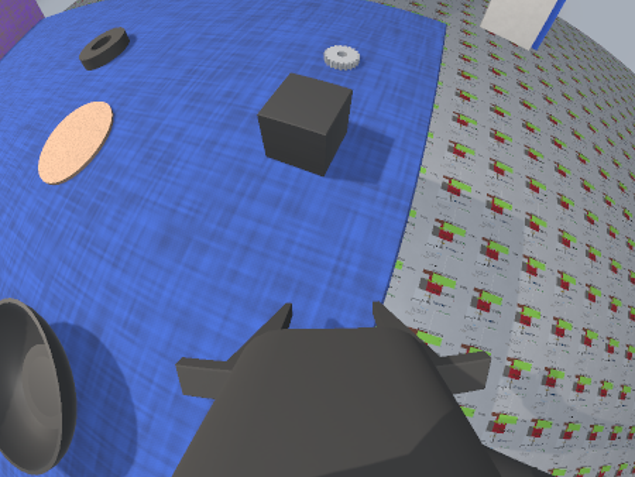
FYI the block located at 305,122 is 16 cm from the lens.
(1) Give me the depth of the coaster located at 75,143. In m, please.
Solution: 0.209 m
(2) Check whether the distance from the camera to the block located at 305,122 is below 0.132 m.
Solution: no
